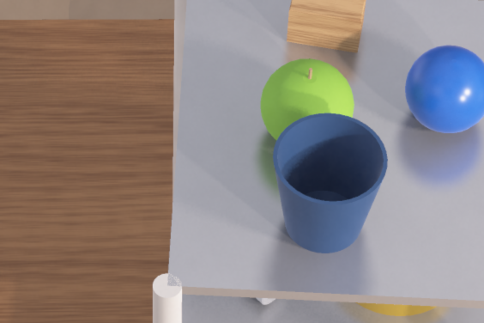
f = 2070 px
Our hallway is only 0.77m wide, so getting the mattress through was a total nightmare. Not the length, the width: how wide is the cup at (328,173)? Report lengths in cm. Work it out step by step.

Depth ≈ 146.8 cm
Edges: (273, 159), (372, 202)
Span in the image = √((372 - 273)² + (202 - 159)²) = 108 px
Actual span = depth · span in the image / focal length = 146.8 · 108 / 2070 = 7.7 cm
